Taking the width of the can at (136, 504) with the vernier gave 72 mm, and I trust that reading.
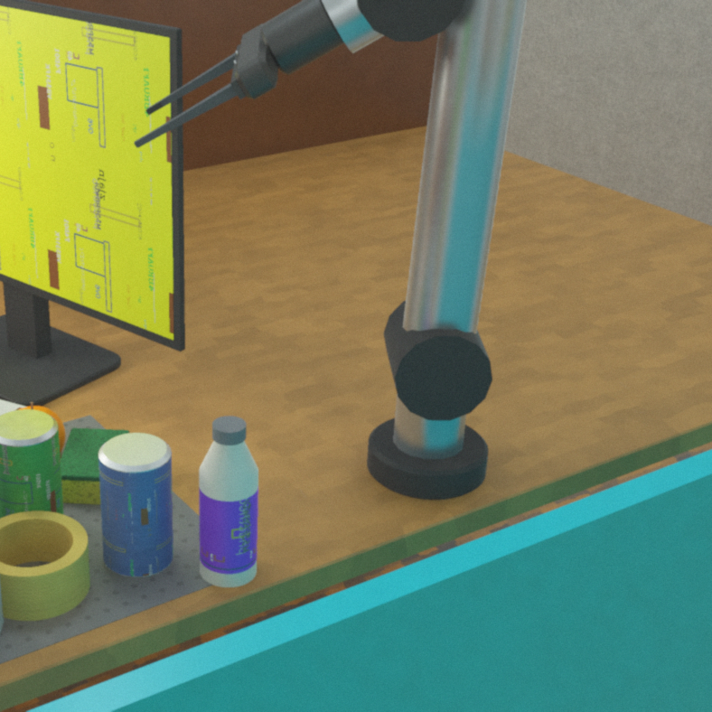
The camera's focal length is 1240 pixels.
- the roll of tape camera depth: 1225 mm
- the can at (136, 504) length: 151 mm
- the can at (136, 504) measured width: 72 mm
